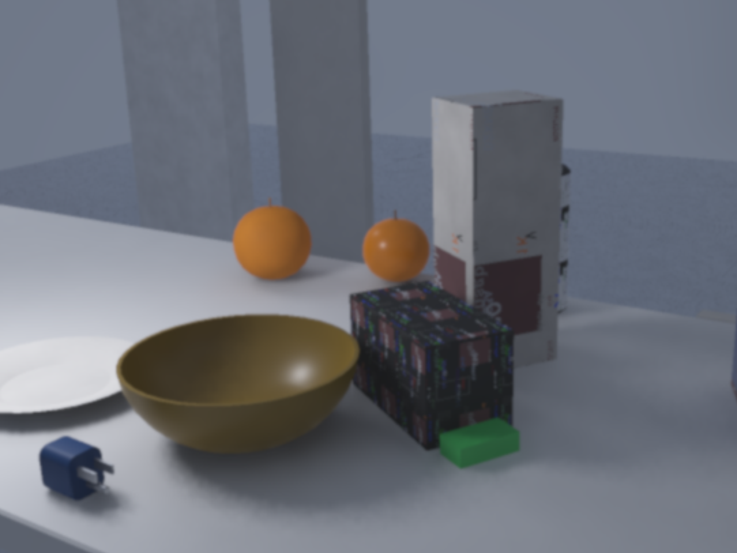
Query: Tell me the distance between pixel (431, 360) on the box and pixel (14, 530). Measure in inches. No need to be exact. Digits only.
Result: 11
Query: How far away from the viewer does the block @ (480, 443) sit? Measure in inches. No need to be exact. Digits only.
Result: 25
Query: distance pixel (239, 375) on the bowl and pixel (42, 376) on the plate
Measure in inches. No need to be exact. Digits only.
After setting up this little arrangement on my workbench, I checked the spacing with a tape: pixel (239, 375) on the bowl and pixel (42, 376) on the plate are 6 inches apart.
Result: 6
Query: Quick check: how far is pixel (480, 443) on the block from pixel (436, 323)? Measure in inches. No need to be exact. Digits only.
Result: 3
